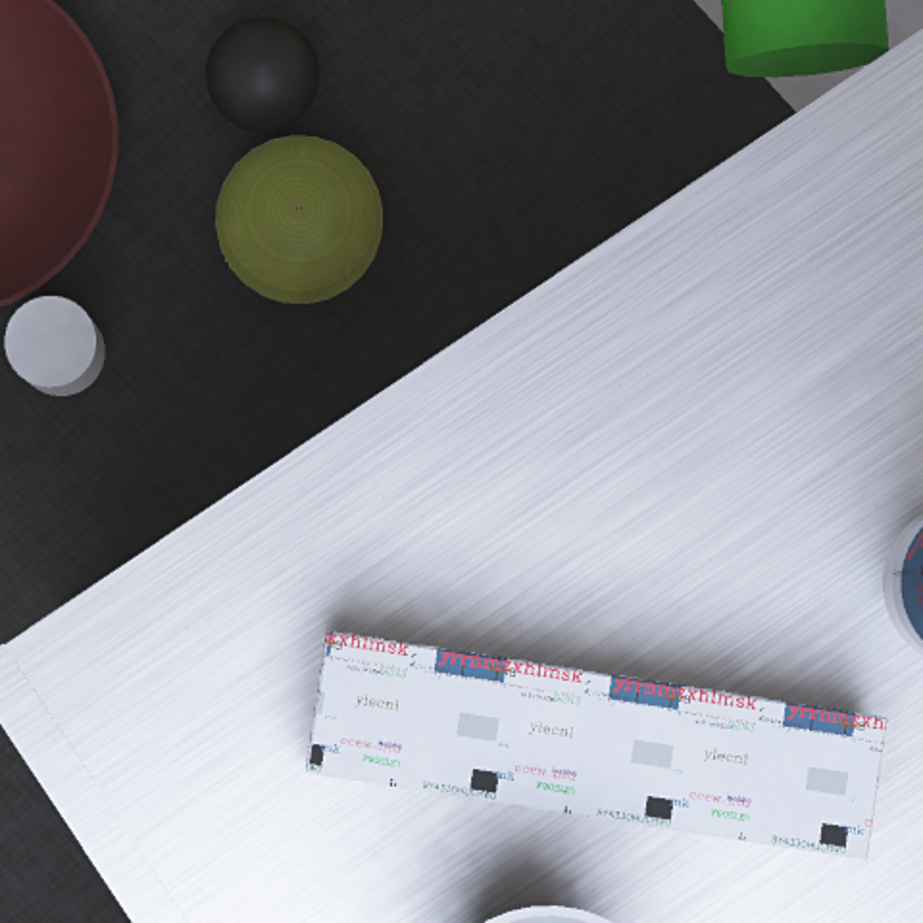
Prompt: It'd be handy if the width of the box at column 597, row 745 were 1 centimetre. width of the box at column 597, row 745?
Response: 5 centimetres wide.

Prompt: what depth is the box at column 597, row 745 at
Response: I'd say 89 centimetres.

